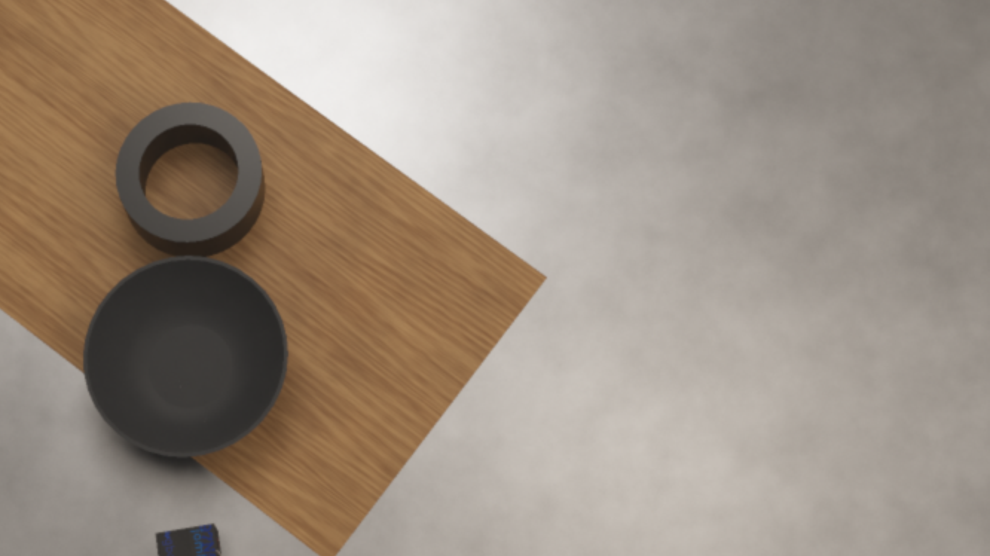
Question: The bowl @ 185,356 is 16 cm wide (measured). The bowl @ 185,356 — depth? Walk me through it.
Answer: True span = 16.0 cm (from the question)
Opposite edges: (113, 428), (257, 284)
Span in the image = √((257 − 113)² + (428 − 284)²) = 204 px
Focal length ≈ 2140 px
Depth = focal length × true span ÷ span in the image = 2140 × 16.0 ÷ 204 = 167.8 cm
